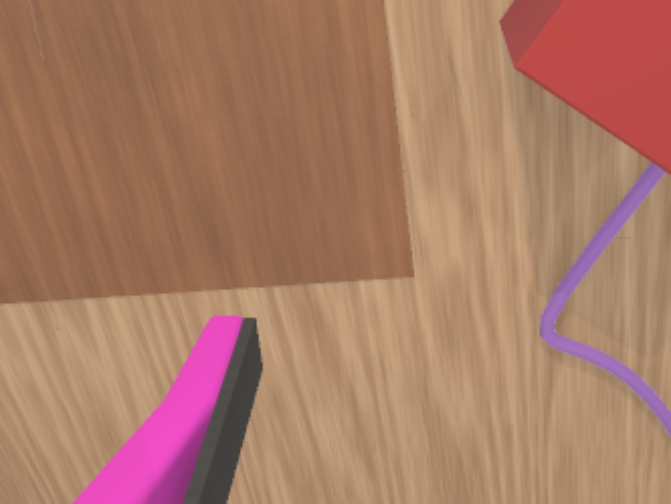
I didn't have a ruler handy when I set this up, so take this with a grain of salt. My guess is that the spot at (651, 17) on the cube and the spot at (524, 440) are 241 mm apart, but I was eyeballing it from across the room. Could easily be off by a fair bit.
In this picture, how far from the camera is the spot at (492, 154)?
Roughly 209 mm from the viewpoint.
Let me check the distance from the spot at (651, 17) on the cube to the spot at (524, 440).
I get 166 mm.
